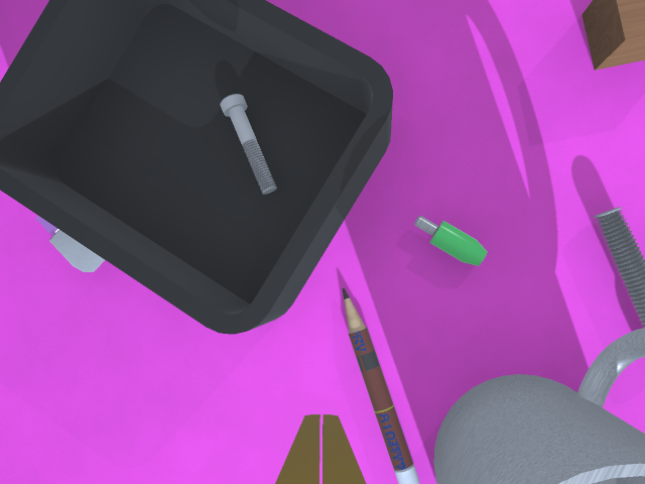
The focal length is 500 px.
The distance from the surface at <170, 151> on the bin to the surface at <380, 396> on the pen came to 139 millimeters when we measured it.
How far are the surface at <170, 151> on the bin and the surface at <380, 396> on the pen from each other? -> 139 millimeters.
